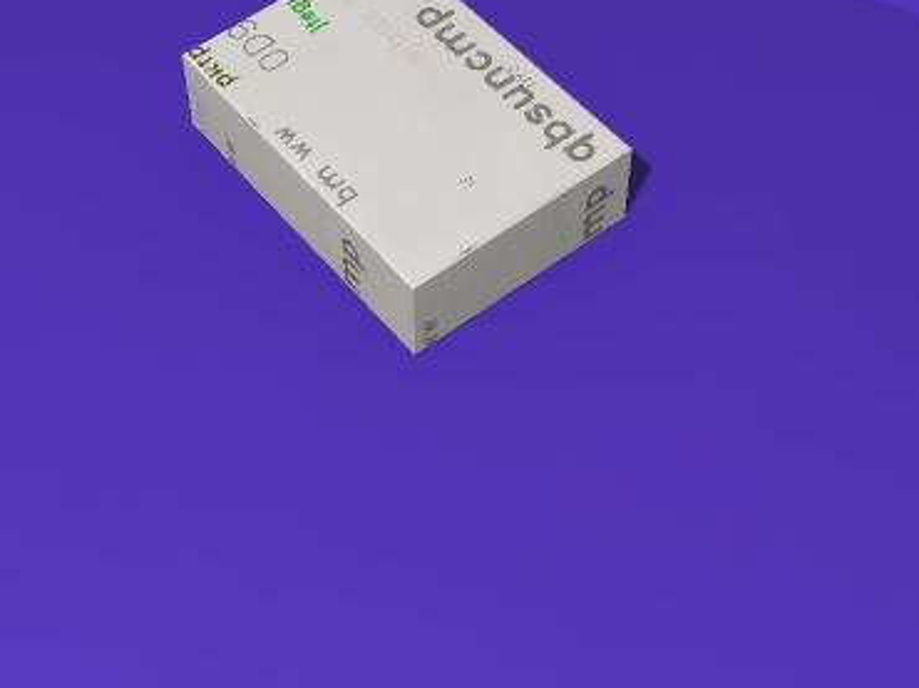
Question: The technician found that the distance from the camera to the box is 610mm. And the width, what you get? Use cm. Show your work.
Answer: Depth ≈ 61.0 cm (your figure)
Edge pixels: (282, 1), (540, 270)
Apparent size = √((540 - 282)² + (270 - 1)²) = 373 px
Focal length ≈ 1980 px
True size = depth × apparent size / focal length = 61.0 × 373 / 1980 = 11.5 cm
